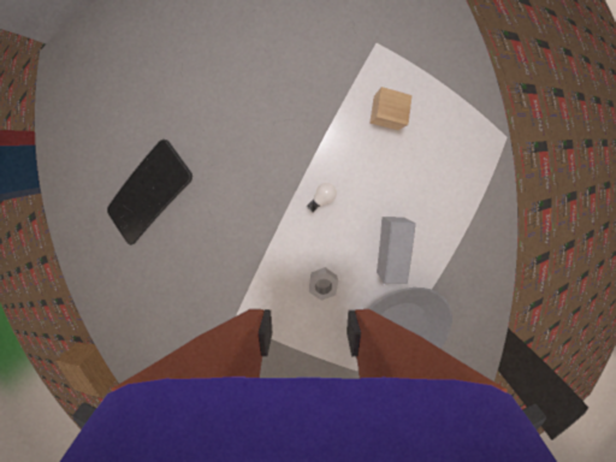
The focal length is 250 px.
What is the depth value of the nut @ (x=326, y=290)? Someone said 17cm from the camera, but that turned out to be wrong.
30cm

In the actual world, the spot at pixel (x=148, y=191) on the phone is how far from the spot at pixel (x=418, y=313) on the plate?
39cm

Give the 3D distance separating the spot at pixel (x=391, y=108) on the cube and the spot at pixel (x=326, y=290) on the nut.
21.7cm

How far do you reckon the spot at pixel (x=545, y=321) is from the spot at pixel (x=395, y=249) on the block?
231.4cm

